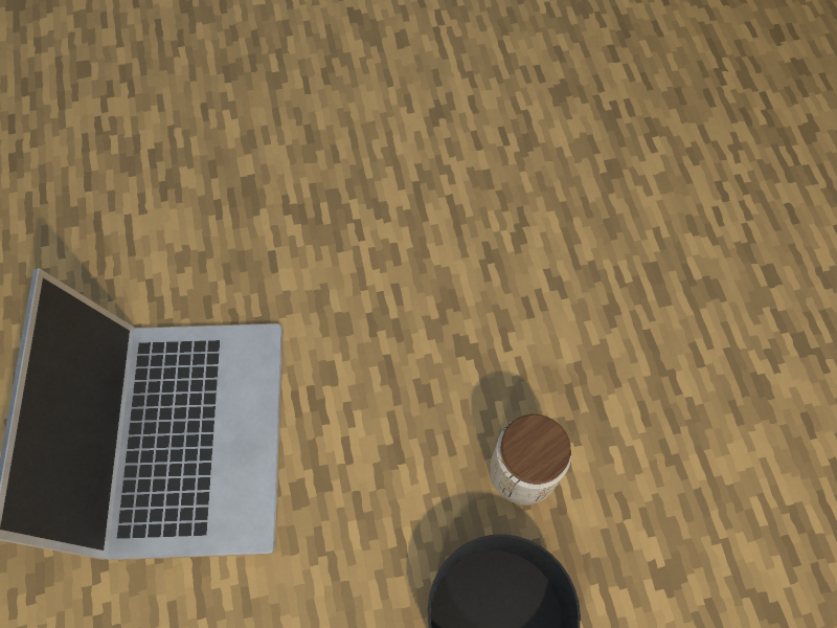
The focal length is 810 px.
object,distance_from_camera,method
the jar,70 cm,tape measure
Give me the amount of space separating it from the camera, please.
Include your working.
Distance ≈ 70.0 cm (given)
So the depth is 70.0 cm.
